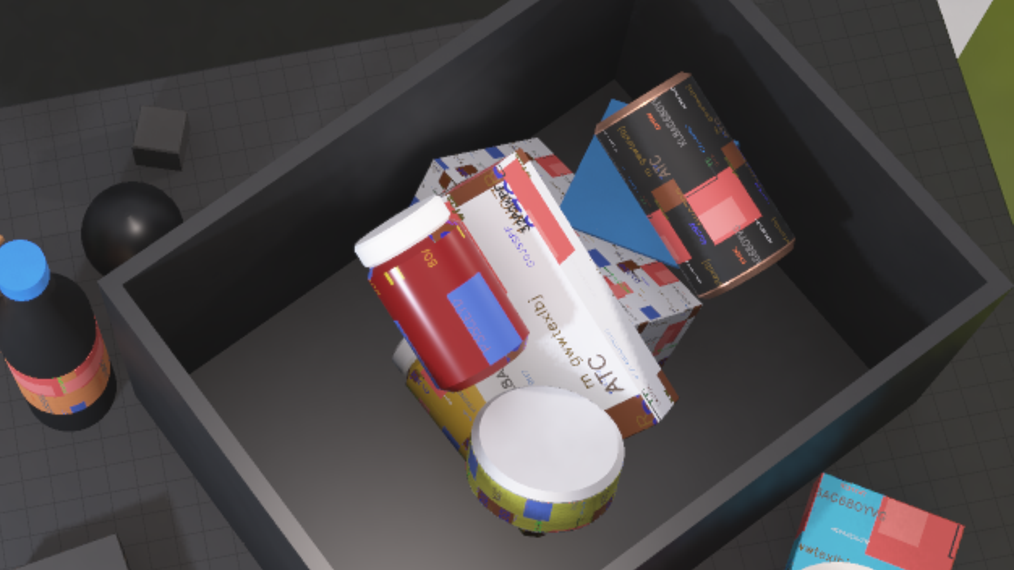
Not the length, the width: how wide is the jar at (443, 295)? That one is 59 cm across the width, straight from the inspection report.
59 cm can't be right. It looks like about 59 mm.
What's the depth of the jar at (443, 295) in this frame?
1174 mm
